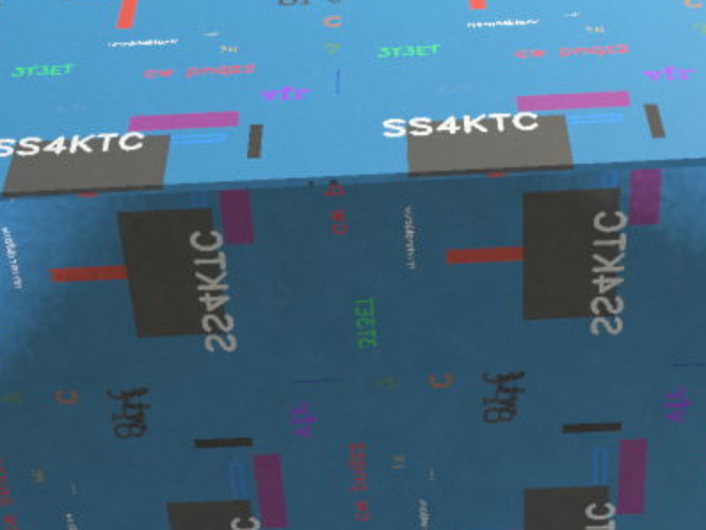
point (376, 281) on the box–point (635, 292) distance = 3.5cm
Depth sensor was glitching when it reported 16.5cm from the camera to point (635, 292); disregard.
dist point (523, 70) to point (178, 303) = 5.8cm
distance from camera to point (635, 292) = 23.3cm
